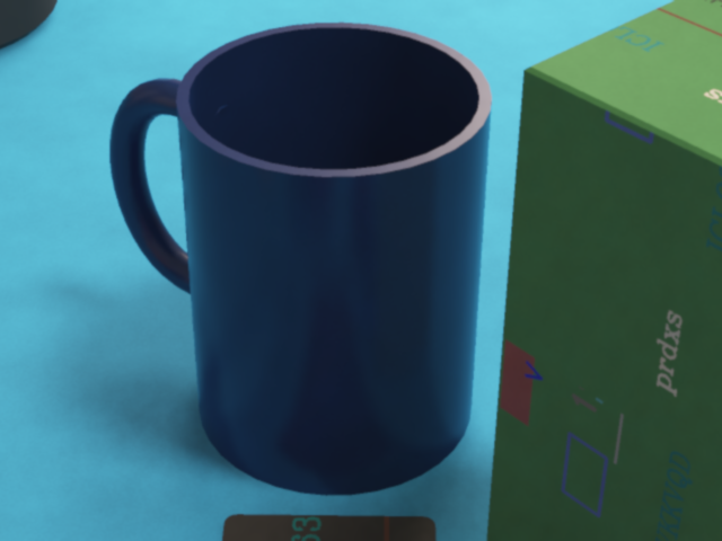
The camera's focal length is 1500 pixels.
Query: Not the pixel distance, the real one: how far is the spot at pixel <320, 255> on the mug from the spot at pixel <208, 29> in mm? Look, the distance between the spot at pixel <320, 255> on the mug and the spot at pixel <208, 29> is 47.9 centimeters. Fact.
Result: 479 mm
